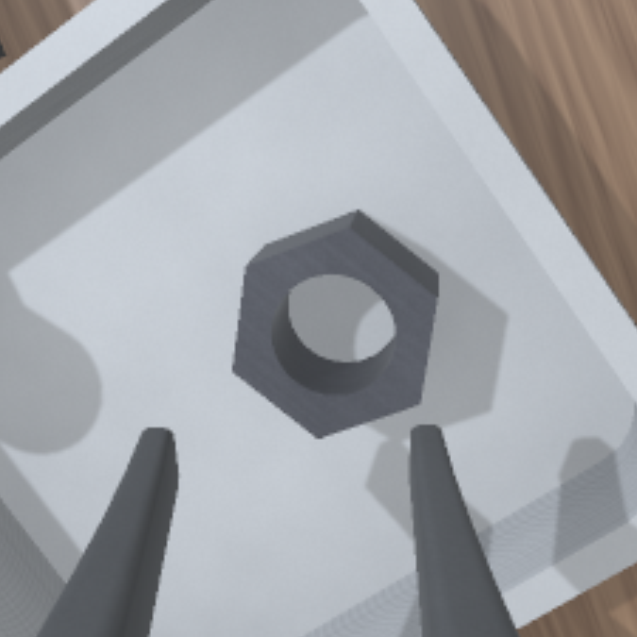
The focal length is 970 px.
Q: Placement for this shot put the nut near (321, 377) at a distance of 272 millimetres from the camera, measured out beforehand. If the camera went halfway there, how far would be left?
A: 136 millimetres
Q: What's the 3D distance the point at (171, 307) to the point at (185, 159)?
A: 44 millimetres
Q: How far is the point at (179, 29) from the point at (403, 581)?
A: 175 millimetres
